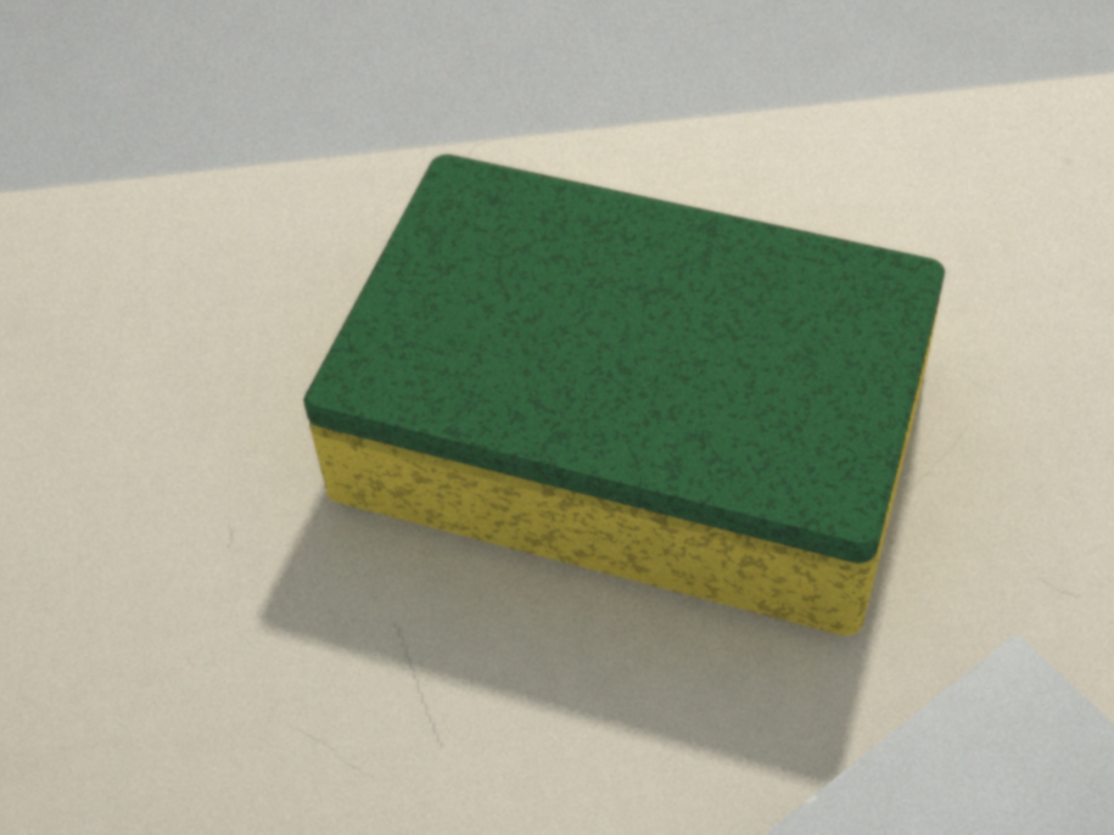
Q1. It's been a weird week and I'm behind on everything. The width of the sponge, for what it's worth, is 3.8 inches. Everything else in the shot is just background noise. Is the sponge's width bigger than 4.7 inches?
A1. no

